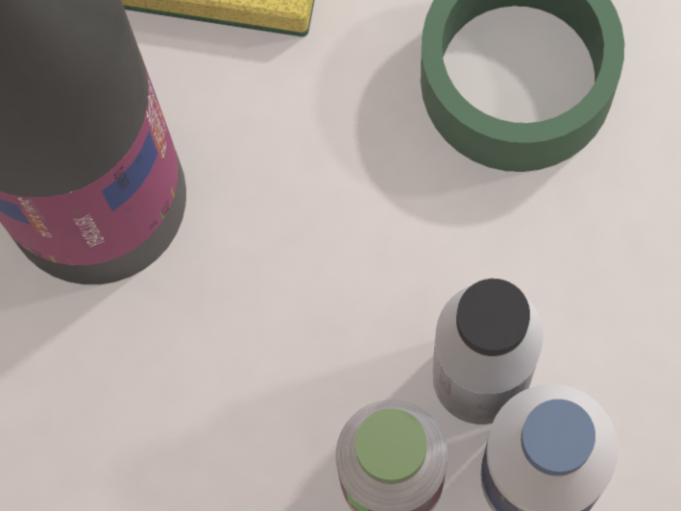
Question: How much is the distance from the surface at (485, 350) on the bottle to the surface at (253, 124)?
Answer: ~22.1 centimetres.

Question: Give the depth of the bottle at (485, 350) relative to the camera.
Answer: ~83.6 centimetres.

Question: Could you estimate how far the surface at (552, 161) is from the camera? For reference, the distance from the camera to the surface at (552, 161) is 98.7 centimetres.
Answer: 98.7 centimetres.

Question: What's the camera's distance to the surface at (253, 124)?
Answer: ~100.4 centimetres.

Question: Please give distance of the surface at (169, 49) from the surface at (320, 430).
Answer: ~20.4 centimetres.

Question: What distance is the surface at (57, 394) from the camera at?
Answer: ~97.5 centimetres.

